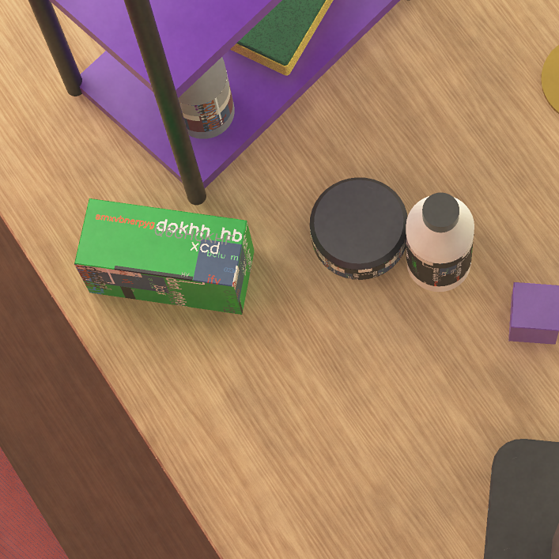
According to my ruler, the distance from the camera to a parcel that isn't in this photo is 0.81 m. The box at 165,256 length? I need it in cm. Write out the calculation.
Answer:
Distance from the camera: about 150.5 cm
Edges: (79, 243), (251, 268)
Size in the image = sqrt((251 - 79)^2 + (268 - 243)^2) = 174 px
Focal length: about 1790 px
Physical size = distance from the camera * size in the image / focal length = 150.5 * 174 / 1790 = 14.6 cm
